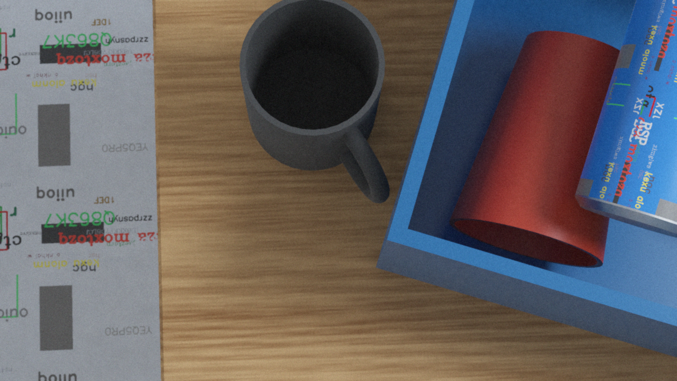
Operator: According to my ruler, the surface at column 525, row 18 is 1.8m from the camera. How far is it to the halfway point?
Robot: That comes to 0.9m.
